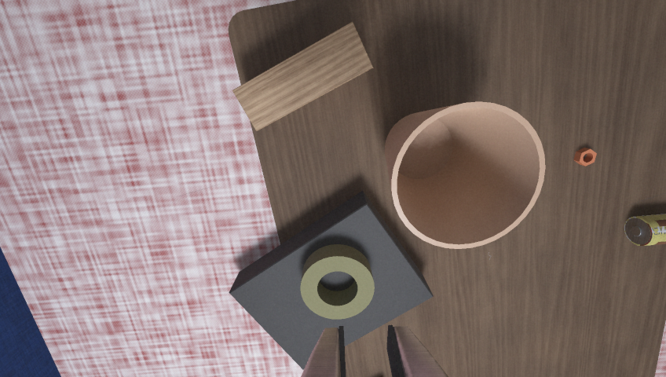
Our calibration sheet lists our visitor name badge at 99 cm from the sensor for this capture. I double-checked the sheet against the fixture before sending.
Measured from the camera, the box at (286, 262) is 26 cm away.
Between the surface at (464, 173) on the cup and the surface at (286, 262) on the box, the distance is 15.9 cm.
